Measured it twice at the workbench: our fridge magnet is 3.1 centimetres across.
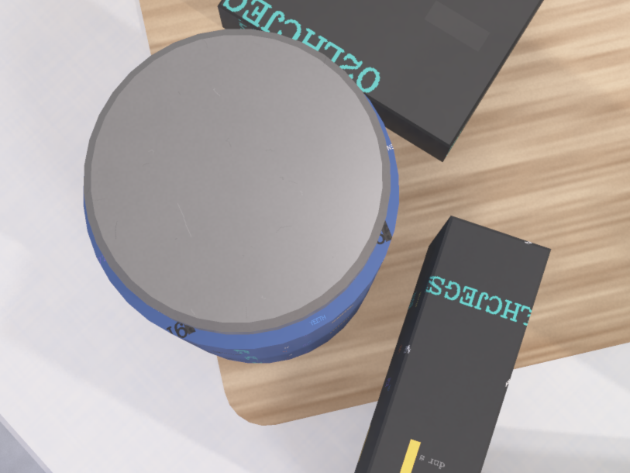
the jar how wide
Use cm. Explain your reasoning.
Distance from the camera ≈ 32.5 cm
Edge pixels: (98, 117), (382, 262)
Apparent size = √((382 − 98)² + (262 − 117)²) = 319 px
Focal length ≈ 1380 px
Physical size = distance from the camera × apparent size ÷ focal length = 32.5 × 319 ÷ 1380 = 7.5 cm
